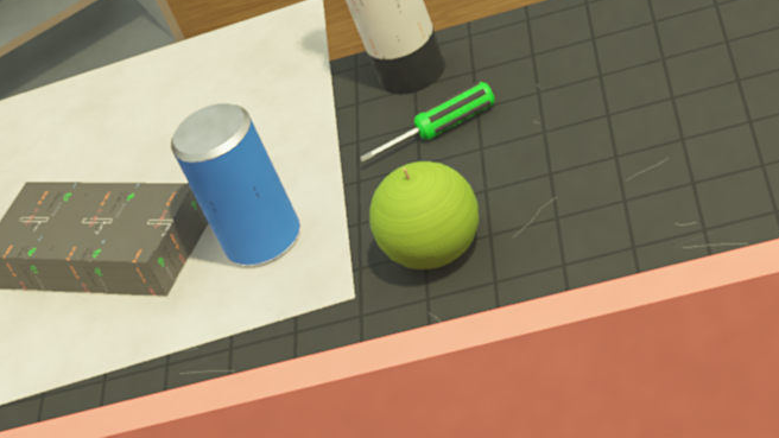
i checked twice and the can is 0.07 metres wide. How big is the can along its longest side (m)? 0.14
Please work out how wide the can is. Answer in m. 0.07
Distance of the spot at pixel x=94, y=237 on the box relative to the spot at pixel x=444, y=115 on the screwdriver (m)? 0.32
